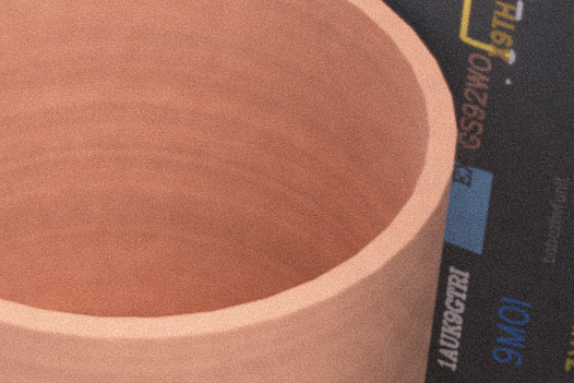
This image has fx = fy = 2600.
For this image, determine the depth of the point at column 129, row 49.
That's 32.7 cm.
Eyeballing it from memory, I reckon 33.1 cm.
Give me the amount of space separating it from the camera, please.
Approximately 32.7 cm.
